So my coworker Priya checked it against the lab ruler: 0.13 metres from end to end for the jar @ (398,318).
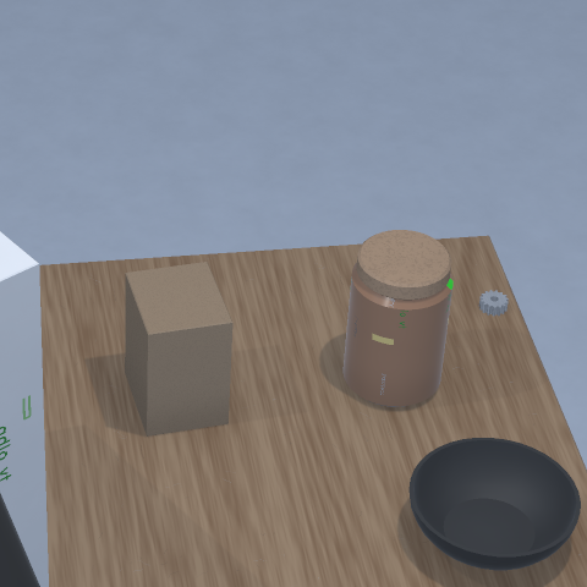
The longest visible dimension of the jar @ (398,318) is 0.13 metres.
